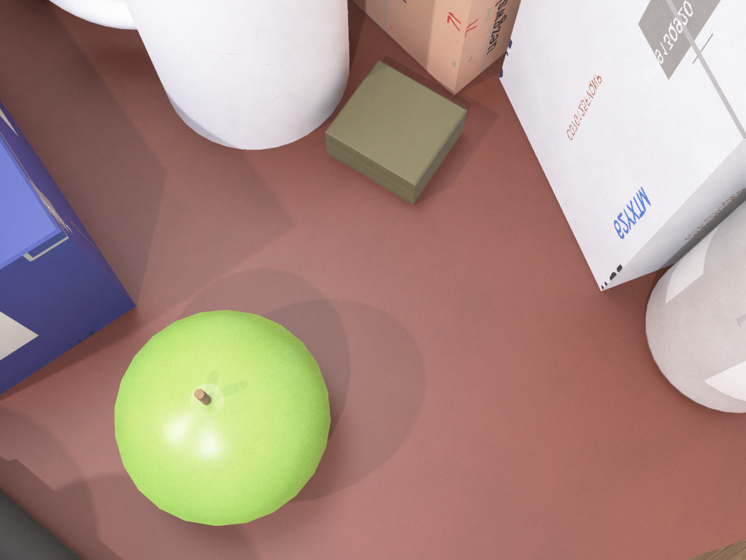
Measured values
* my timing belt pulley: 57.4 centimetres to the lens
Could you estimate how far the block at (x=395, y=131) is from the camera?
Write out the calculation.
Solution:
Real span ≈ 3.7 cm
Endpoints: (347, 102), (443, 159)
Span in pixels = sqrt((443 - 347)^2 + (159 - 102)^2) = 112 px
Focal length ≈ 840 px
Depth = focal length * real span / span in pixels = 840 * 3.7 / 112 = 27.8 cm
